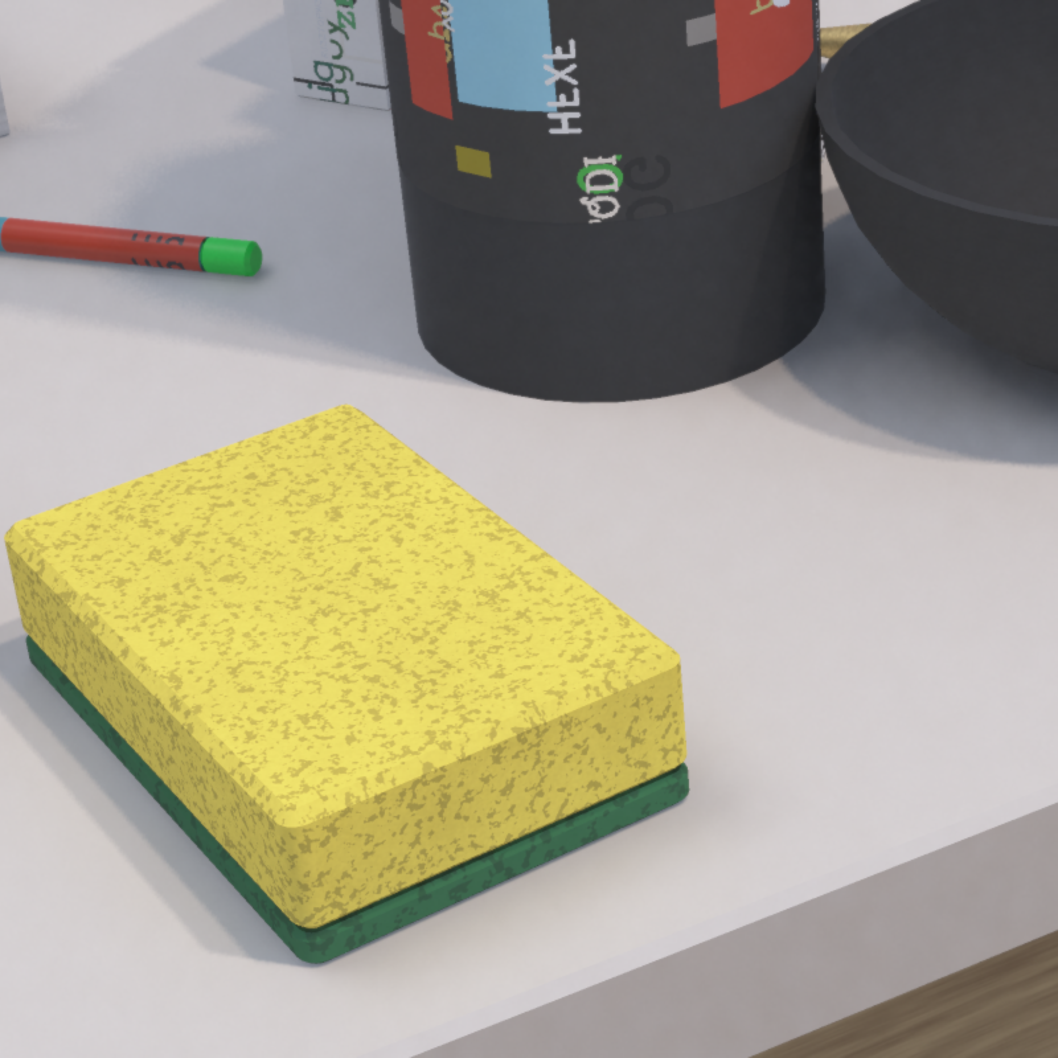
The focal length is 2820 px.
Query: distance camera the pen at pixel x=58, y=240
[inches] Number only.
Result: 25.5
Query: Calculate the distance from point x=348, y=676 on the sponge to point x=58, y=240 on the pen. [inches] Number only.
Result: 9.4
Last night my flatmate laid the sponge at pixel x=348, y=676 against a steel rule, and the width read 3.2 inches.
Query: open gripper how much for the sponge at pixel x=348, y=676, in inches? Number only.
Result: 3.2
